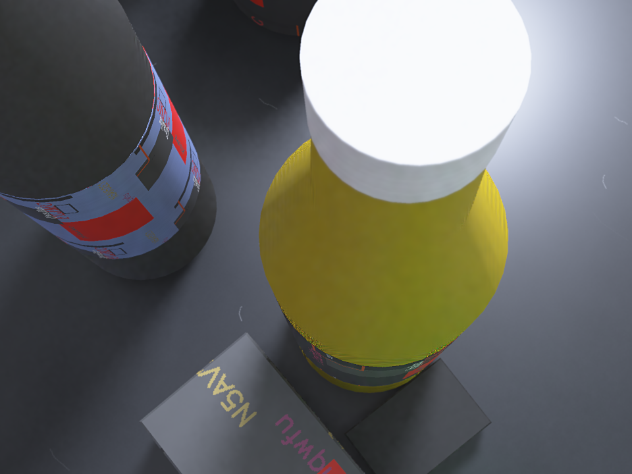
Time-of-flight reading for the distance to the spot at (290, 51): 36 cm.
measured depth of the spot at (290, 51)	36 cm.
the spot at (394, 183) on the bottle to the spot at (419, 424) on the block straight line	21 cm.
